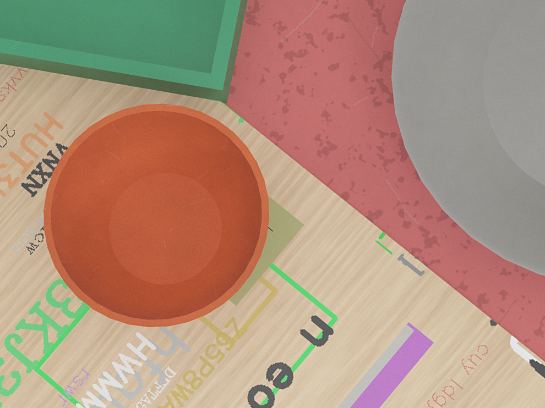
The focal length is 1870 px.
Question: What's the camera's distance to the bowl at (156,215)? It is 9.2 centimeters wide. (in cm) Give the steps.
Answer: Actual size ≈ 9.2 cm (from the question)
Edge pixels: (71, 290), (240, 140)
Size in pixels = sqrt((240 - 71)^2 + (290 - 140)^2) = 226 px
Depth = focal length * actual size / size in pixels = 1870 * 9.2 / 226 = 76.1 cm
